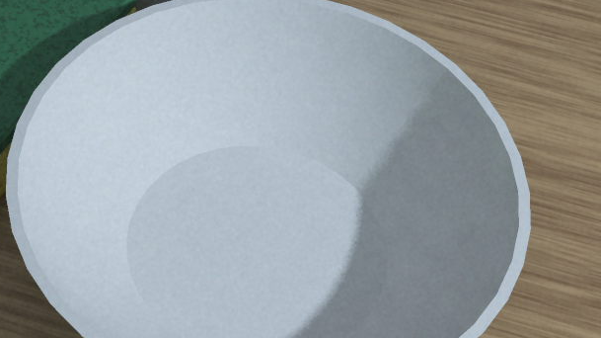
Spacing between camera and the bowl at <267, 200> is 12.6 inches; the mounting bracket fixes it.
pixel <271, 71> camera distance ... 13 inches
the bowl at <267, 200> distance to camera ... 12.6 inches
